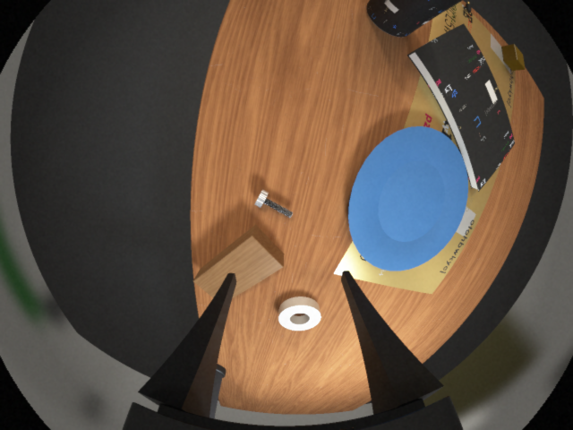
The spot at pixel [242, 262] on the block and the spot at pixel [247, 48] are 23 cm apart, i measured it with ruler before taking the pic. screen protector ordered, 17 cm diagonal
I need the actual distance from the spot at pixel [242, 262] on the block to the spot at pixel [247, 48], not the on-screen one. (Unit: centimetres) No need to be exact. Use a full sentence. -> Measured in 3D, the distance from the spot at pixel [242, 262] on the block to the spot at pixel [247, 48] is 23 cm.
